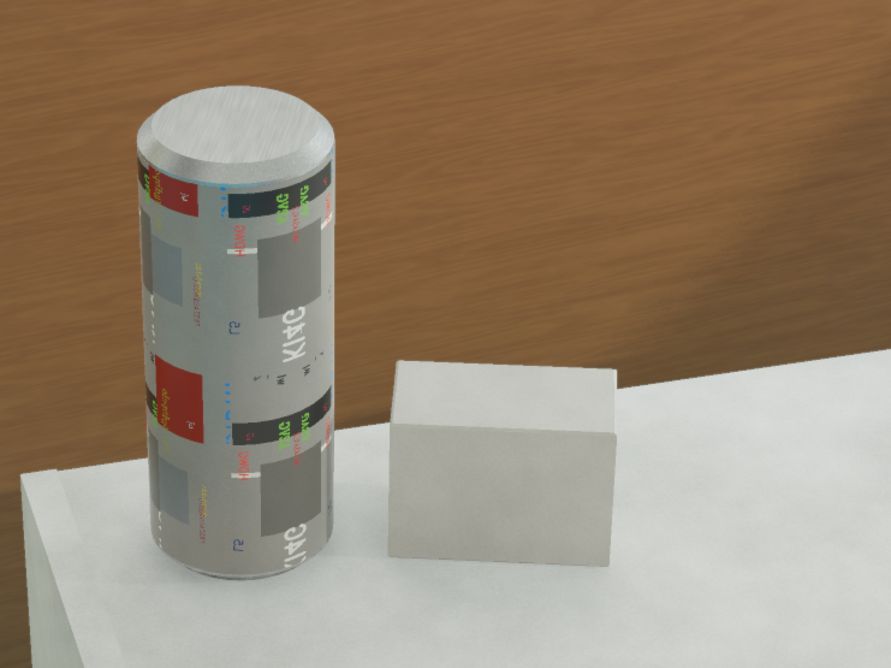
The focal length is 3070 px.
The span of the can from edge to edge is 5.2 cm.
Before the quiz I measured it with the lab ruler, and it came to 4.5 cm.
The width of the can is 4.5 cm.
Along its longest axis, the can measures 12 cm.
